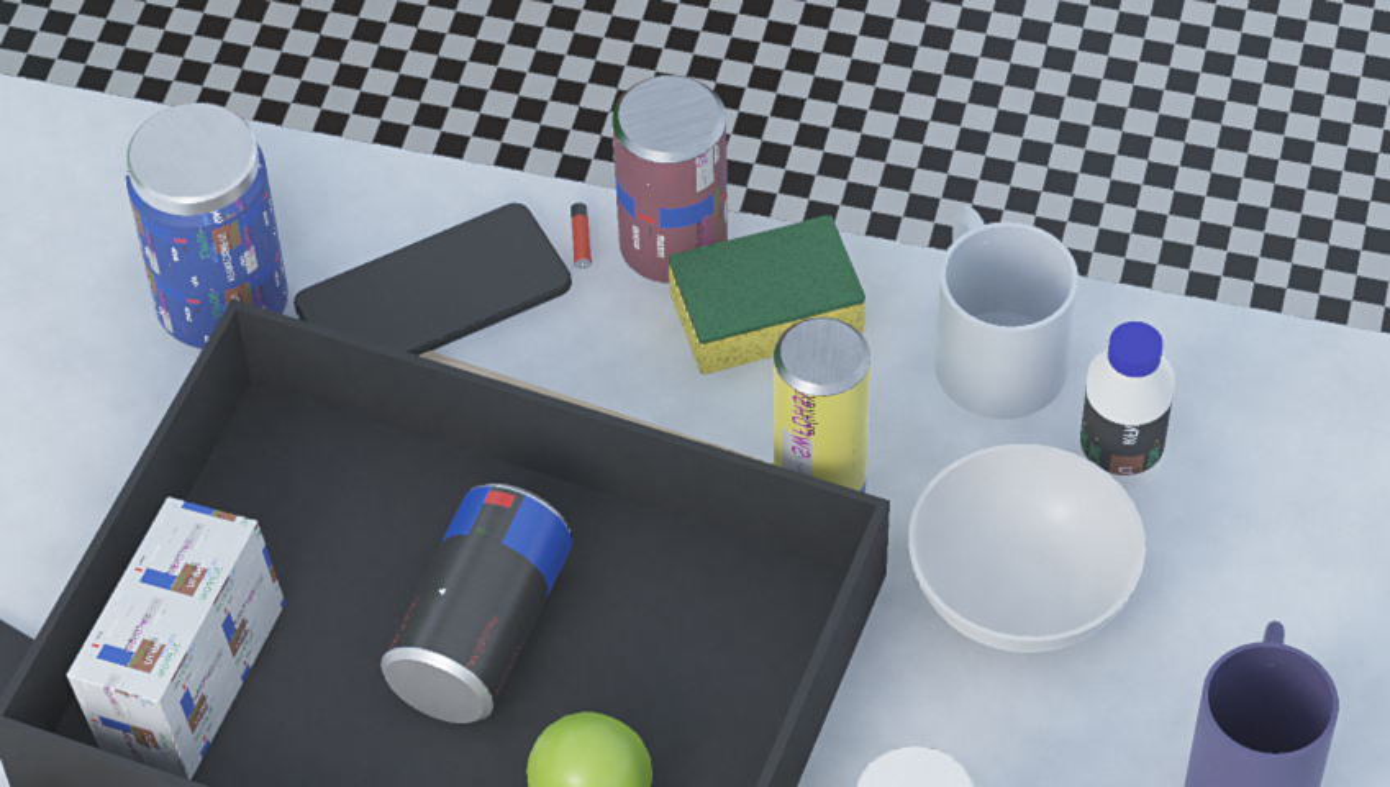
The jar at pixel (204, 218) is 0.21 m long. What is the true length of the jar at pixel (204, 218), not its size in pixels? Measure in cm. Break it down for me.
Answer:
True span ≈ 21.0 cm (your figure)
Answer: 21.0 cm
